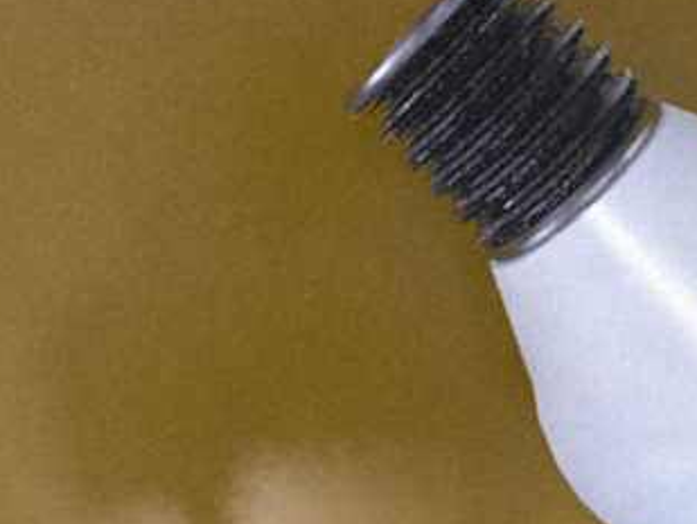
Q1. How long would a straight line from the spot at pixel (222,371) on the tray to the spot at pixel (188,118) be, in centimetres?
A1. 3.6

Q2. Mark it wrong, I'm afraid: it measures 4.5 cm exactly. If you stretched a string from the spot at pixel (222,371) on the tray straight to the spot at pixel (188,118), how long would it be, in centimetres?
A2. 4.5

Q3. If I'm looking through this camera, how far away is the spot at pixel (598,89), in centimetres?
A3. 14

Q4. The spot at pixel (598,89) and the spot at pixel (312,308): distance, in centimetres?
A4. 6.7

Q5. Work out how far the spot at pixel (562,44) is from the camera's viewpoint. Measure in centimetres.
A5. 13.8

